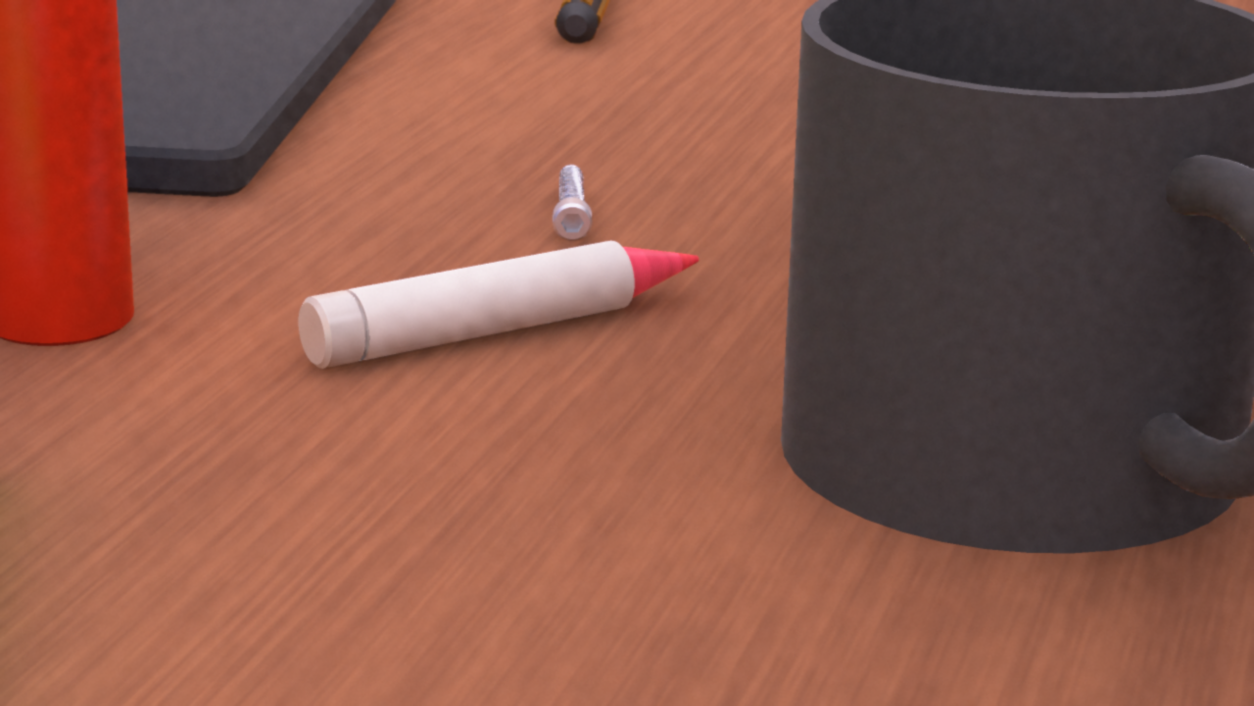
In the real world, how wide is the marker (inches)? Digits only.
0.6

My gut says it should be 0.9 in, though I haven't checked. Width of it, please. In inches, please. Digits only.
0.6

